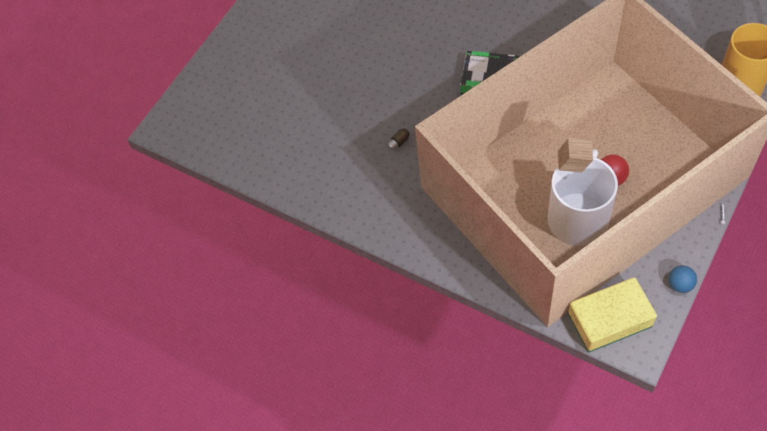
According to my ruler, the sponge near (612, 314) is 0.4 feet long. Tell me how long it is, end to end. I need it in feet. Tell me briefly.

0.4 feet, as you mentioned.

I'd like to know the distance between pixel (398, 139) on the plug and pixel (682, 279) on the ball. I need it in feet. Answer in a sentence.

I get 1.8 feet.

